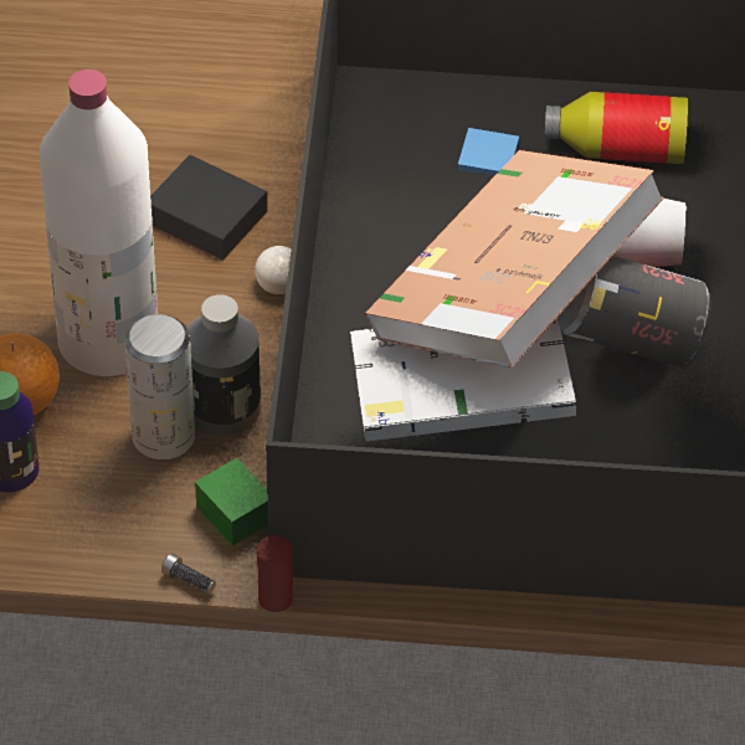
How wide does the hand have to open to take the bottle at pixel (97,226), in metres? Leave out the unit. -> 0.09
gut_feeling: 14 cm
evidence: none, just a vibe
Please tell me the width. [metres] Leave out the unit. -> 0.09
